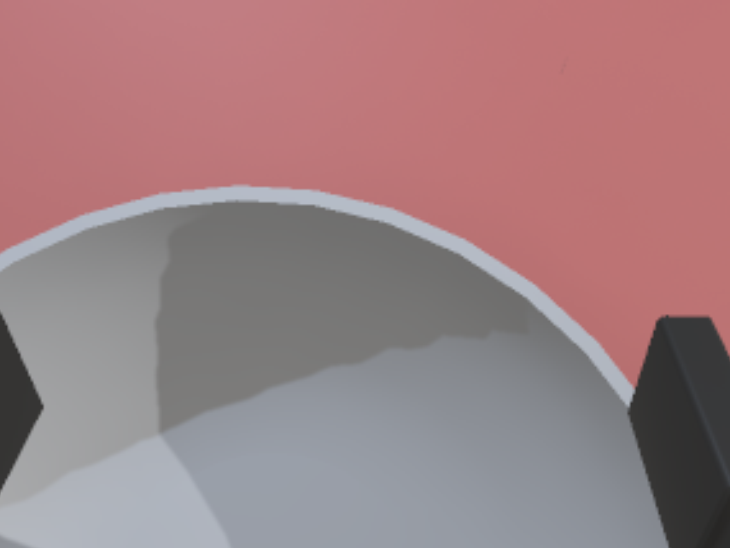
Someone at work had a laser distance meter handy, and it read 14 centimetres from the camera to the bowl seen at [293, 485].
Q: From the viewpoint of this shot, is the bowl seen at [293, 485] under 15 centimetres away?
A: yes
